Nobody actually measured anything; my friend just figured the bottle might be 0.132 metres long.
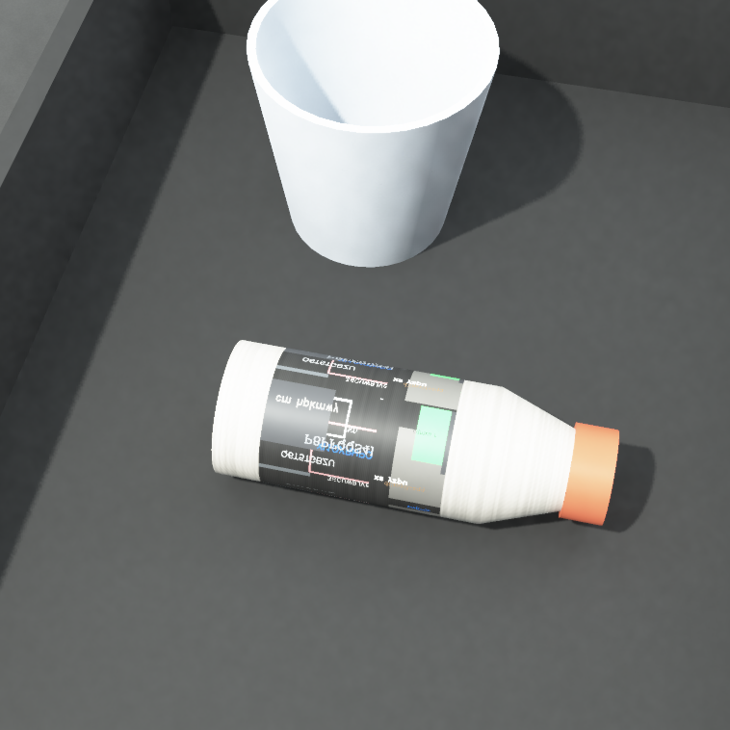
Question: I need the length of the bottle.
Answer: Around 0.122 metres

